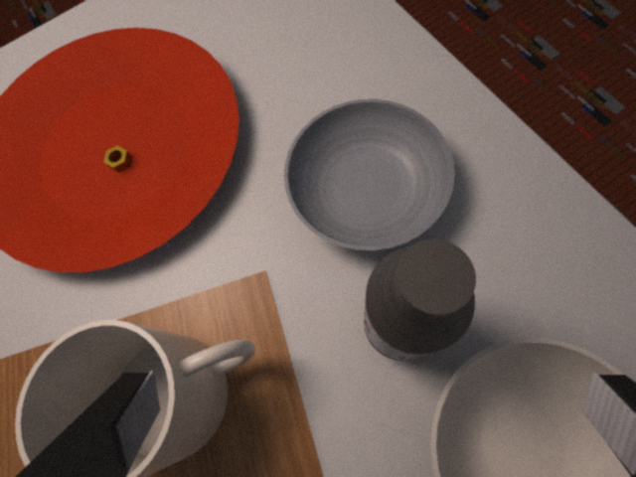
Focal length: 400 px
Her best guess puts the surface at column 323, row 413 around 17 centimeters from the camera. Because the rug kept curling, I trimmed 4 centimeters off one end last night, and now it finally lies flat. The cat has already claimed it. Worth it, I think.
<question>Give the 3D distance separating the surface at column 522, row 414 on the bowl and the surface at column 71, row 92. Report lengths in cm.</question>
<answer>47 centimeters</answer>
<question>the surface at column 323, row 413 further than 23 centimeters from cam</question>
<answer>yes</answer>
